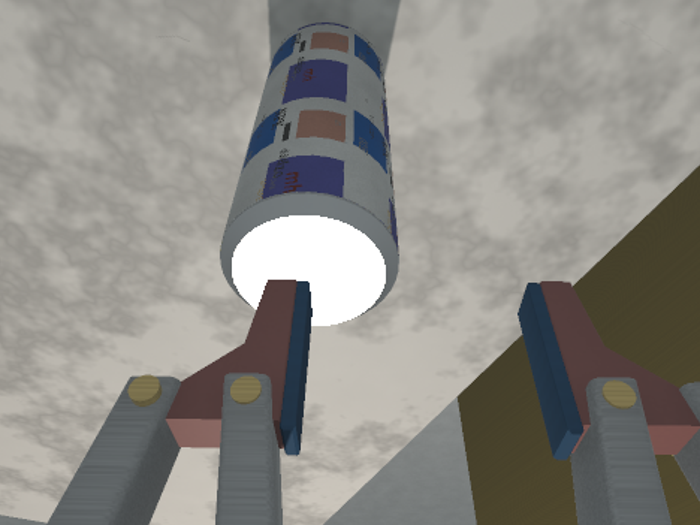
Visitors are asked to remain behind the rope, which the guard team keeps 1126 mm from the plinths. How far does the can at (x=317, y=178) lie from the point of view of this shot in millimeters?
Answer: About 152 mm.
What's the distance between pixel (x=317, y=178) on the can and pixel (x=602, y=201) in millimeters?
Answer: About 215 mm.
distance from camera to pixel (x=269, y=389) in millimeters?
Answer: About 83 mm.
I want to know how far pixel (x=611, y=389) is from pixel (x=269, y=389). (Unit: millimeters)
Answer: About 50 mm.
